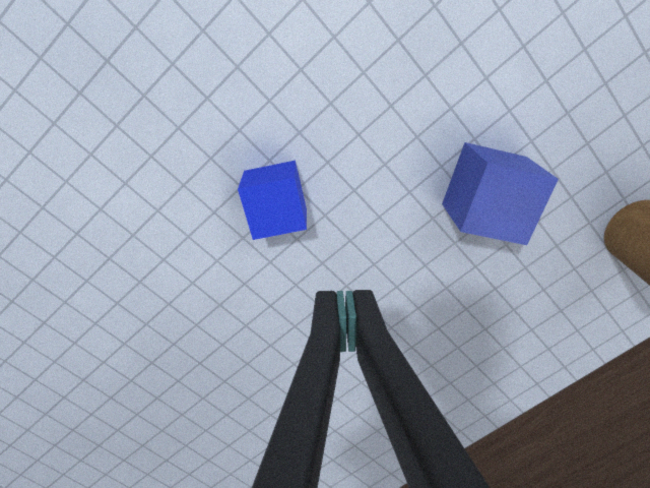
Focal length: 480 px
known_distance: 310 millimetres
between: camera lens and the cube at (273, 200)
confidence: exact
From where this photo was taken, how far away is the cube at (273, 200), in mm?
310 millimetres
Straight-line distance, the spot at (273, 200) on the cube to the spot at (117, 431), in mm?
294 millimetres
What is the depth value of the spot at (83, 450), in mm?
458 millimetres
